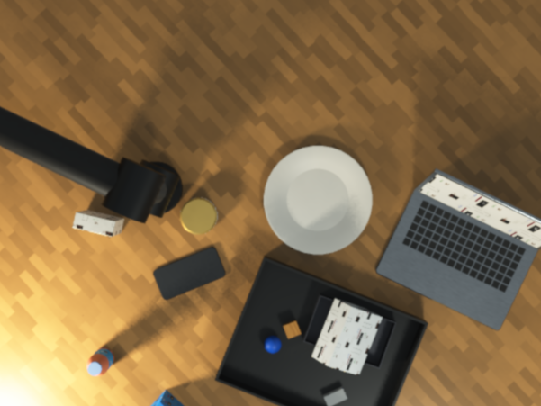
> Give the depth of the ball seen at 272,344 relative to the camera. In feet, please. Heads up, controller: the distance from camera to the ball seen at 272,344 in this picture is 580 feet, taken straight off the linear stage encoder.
Roughly 9 feet. The 580 feet figure must have the wrong number or unit.
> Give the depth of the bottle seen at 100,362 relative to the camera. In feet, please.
8.7 feet
